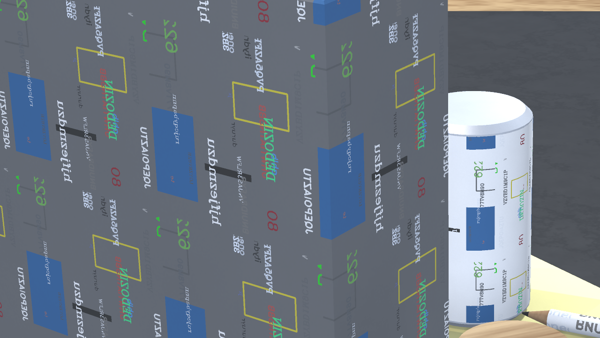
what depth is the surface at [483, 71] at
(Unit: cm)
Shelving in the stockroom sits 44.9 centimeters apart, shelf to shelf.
Roughly 378.2 centimeters from the viewpoint.

